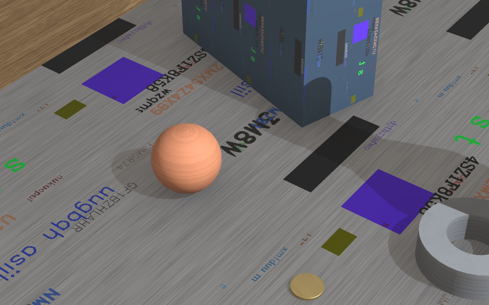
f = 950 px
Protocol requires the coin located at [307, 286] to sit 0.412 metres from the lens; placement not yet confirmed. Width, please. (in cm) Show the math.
Depth ≈ 51.7 cm
Edge pixels: (290, 287), (324, 287)
Span in pixels = 324 - 290 = 34 px
True span = depth · span in pixels / focal length = 51.7 · 34 / 950 = 1.9 cm
